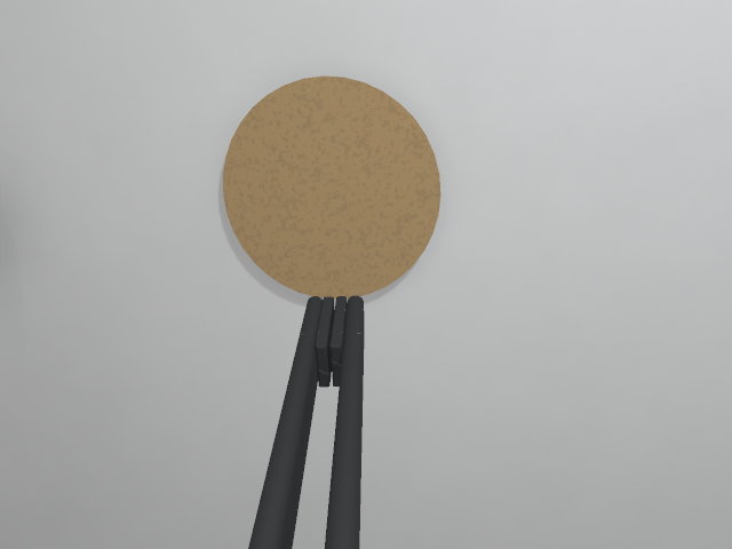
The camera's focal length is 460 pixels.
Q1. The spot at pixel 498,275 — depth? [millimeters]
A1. Roughly 222 mm.

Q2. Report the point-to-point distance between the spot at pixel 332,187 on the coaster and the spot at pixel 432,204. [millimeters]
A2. About 47 mm, straight-line.

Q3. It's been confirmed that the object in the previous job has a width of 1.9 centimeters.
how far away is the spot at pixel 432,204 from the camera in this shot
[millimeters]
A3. That's 211 mm.

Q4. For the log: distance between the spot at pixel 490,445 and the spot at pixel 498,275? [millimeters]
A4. Approximately 98 mm.

